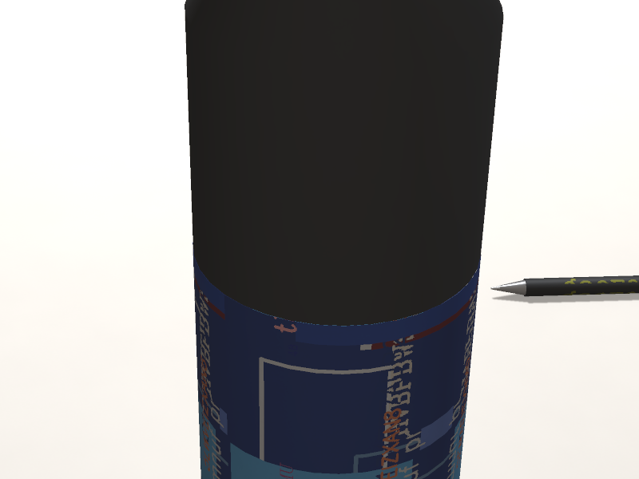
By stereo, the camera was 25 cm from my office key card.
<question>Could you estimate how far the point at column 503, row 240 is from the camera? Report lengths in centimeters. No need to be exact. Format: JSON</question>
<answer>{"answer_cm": 72}</answer>
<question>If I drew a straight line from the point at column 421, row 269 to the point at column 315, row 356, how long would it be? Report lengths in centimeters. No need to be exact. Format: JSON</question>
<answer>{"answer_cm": 4}</answer>
